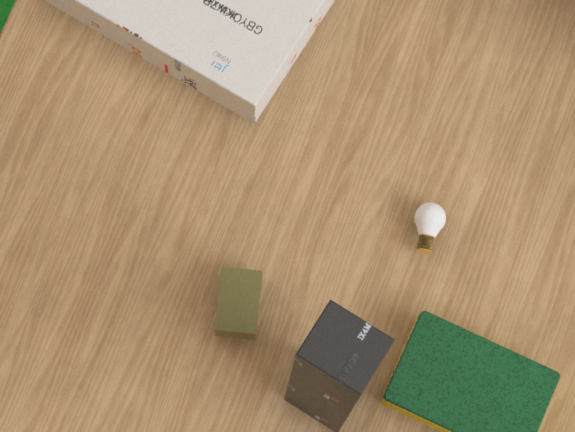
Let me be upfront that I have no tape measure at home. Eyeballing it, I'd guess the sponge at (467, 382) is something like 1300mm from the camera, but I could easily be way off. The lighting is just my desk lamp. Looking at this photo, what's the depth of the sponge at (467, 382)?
Its depth is about 995mm.
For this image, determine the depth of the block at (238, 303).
About 1006mm from the camera.
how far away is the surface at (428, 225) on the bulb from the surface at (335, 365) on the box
They're about 227mm apart.
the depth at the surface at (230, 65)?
Close to 1036mm.
